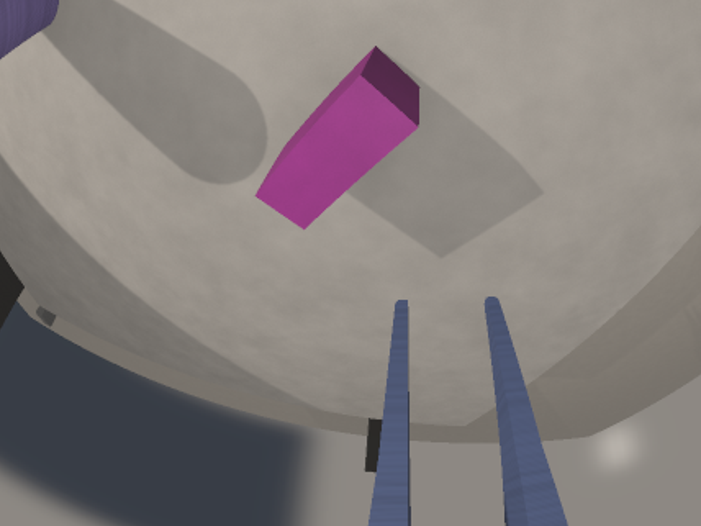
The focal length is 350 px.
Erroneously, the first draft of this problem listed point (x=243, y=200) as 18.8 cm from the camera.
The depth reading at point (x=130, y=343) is 57 cm.
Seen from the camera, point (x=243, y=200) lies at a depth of 25.2 cm.
